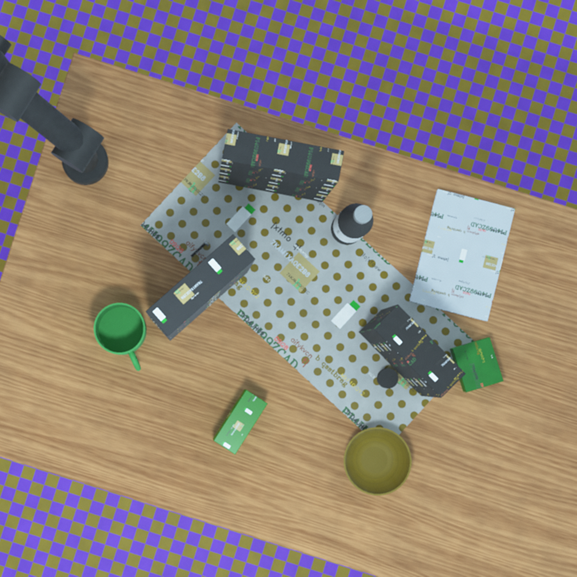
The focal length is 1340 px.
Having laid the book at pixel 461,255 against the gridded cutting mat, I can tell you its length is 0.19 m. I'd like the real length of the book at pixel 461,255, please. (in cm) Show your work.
Physical size ≈ 19.0 cm (given)
So the length is 19.0 cm.
